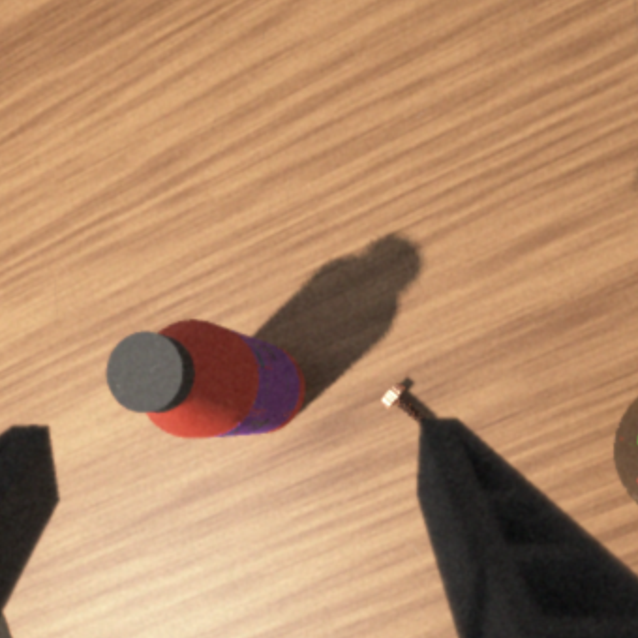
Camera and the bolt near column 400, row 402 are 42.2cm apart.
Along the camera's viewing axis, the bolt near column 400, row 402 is 42.2cm out.
